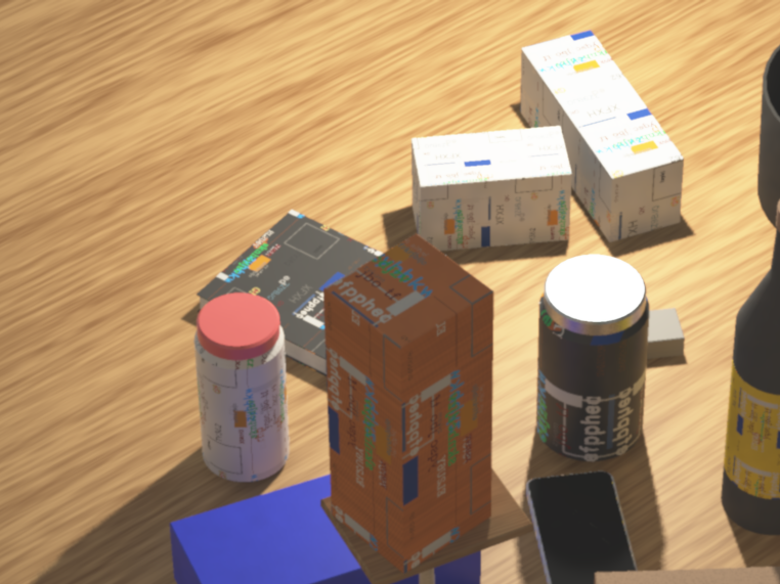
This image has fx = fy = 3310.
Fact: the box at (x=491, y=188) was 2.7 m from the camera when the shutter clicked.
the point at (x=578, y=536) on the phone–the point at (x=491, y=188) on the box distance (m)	0.3
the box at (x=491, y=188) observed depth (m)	2.7
